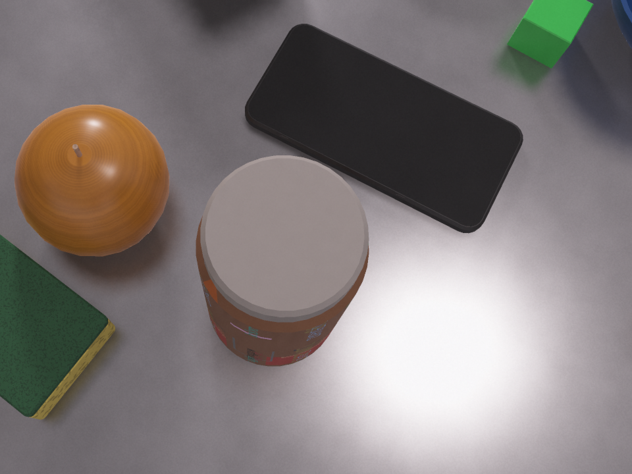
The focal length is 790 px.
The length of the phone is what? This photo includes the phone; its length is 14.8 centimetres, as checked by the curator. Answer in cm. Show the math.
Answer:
Actual span ~ 14.8 cm (your figure)
So the length is 14.8 cm.
